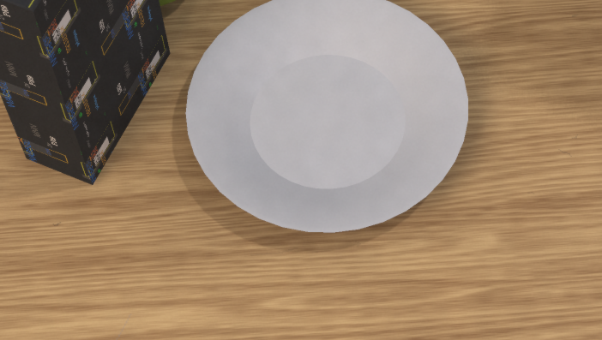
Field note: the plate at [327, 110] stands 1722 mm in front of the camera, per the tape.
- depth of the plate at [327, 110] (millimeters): 1722
